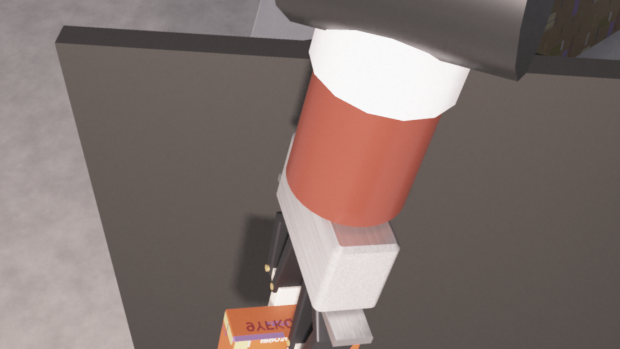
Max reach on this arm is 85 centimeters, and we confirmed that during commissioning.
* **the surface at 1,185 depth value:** 203 centimeters
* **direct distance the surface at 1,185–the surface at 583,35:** 133 centimeters
